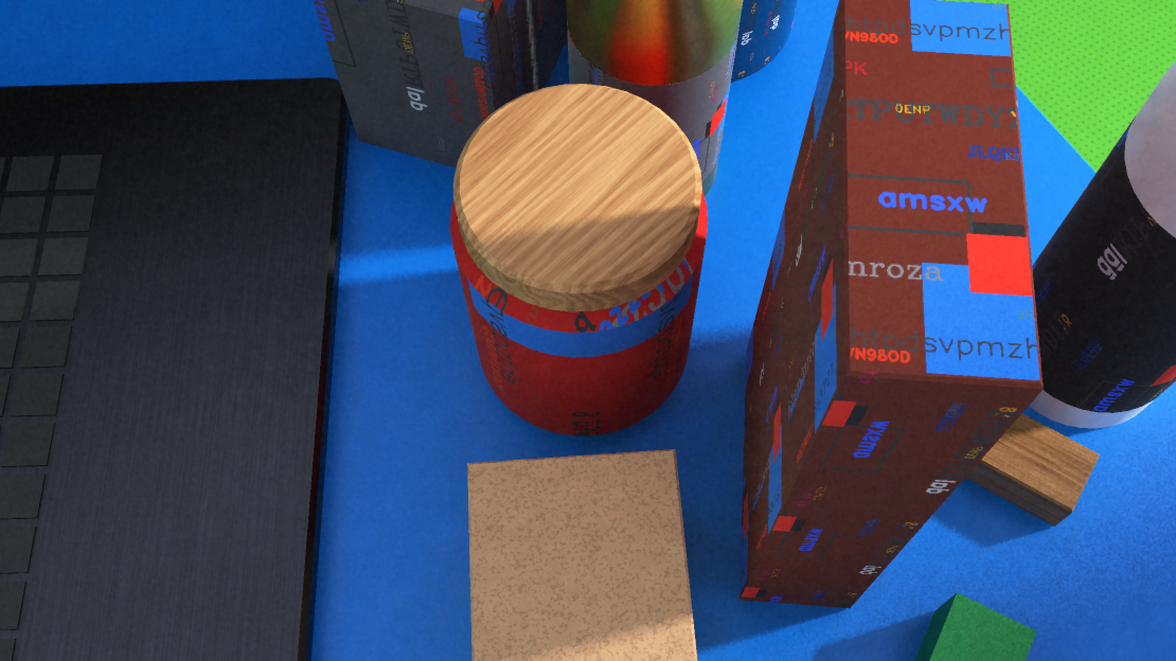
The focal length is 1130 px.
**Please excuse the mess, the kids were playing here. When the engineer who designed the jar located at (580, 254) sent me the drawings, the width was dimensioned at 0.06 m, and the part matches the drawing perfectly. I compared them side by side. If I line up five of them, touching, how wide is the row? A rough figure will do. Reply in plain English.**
That would be 0.3 m.

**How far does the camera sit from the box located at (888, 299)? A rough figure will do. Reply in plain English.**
The distance from the camera to the box located at (888, 299) is 0.18 m.

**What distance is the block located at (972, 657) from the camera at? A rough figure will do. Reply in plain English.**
The range from the camera to the block located at (972, 657) is 0.29 m.

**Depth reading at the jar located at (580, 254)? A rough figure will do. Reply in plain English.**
The depth of the jar located at (580, 254) is 0.26 m.

